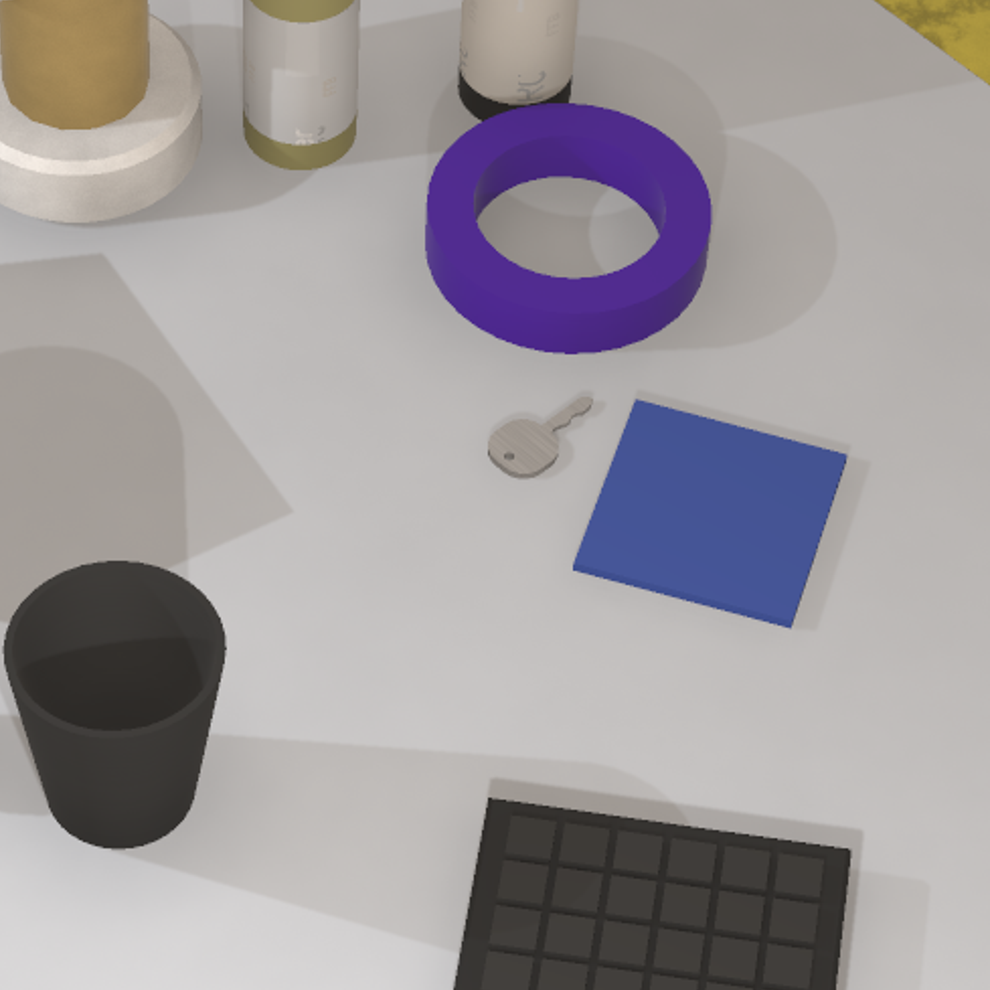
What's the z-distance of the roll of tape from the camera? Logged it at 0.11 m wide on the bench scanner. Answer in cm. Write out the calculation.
Physical size ~ 11.0 cm (your figure)
Opposite edges: (426, 216), (708, 240)
Apparent size = sqrt((708 - 426)**2 + (240 - 216)**2) = 283 px
Focal length ~ 4280 px
Distance from the camera = focal length * physical size / apparent size = 4280 * 11.0 / 283 = 166.4 cm
